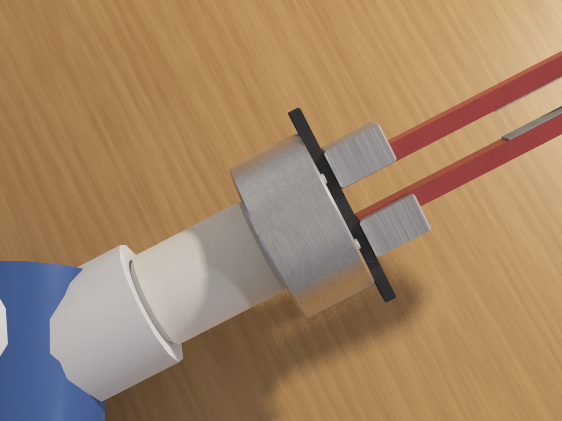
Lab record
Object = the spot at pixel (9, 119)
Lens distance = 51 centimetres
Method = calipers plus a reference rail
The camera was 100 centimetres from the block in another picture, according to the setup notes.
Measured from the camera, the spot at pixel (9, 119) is 51 centimetres away.
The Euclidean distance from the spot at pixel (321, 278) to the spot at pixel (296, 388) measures 10 centimetres.
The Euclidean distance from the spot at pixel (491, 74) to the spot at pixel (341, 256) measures 18 centimetres.
